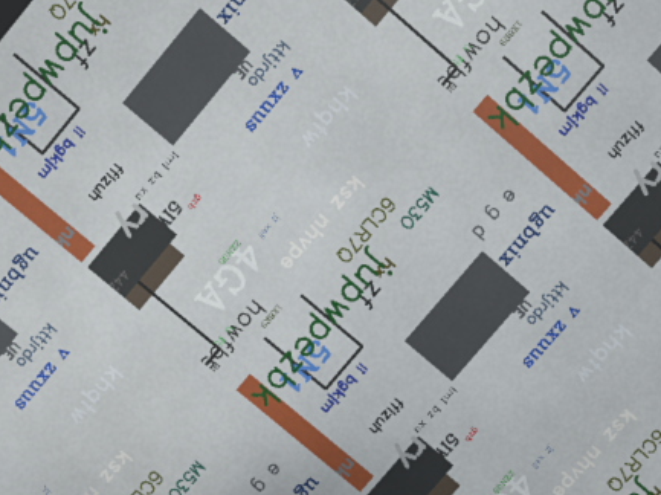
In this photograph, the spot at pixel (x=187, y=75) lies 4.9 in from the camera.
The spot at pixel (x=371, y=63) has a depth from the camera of 4.9 in.
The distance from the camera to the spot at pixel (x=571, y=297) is 4.9 in.
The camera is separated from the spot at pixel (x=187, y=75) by 4.9 in.
